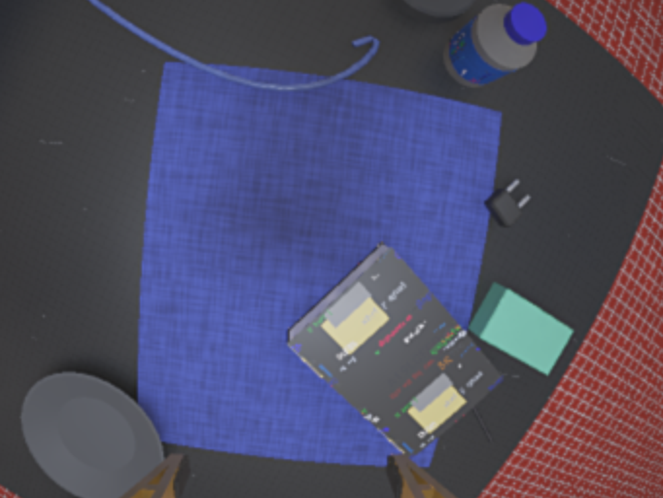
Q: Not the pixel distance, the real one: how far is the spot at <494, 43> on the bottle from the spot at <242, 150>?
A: Approximately 23 centimetres.
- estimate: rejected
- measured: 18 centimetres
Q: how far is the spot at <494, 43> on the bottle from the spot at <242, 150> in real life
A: 18 centimetres, as you mentioned.
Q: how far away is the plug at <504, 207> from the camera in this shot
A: 30 centimetres.
